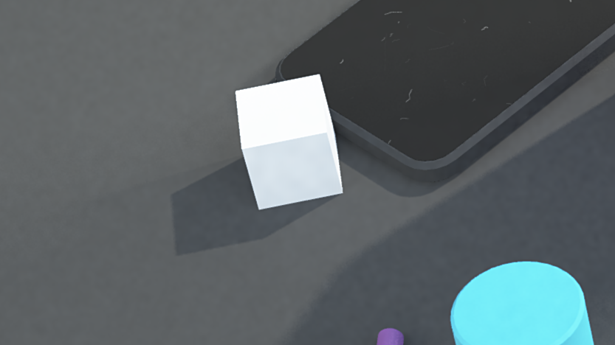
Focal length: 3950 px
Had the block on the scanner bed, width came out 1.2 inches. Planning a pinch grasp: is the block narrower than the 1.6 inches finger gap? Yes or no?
yes
